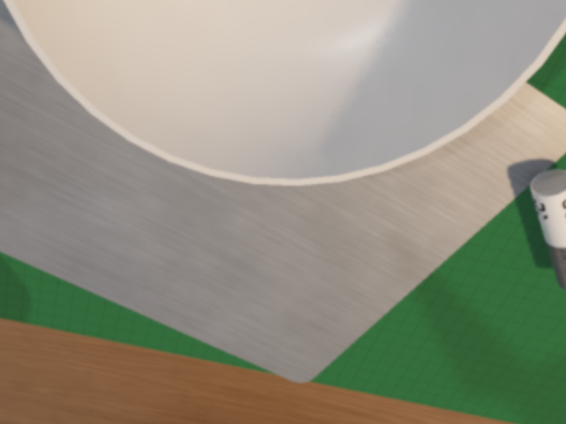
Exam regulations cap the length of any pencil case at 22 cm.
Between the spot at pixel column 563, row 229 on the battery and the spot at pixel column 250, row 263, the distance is 15.1 cm.
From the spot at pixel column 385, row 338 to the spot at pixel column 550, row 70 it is 17.5 cm.
